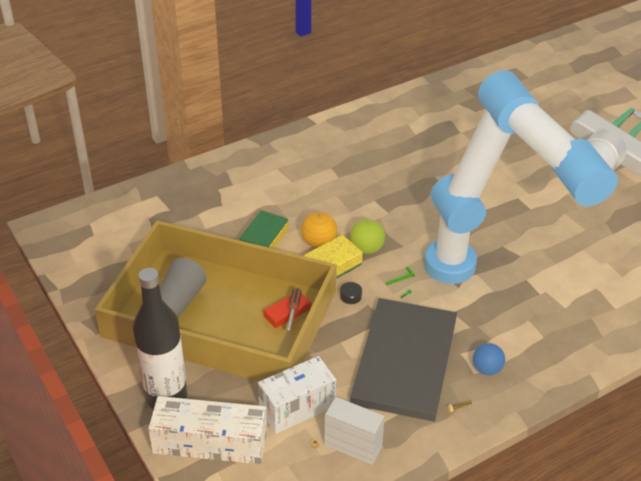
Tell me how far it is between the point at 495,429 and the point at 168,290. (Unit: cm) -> Around 65 cm.
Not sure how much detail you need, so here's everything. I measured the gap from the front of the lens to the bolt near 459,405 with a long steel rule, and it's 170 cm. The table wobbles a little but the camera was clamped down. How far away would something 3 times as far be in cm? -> That comes to 510 cm.
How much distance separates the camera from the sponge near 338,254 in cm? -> The depth is 193 cm.
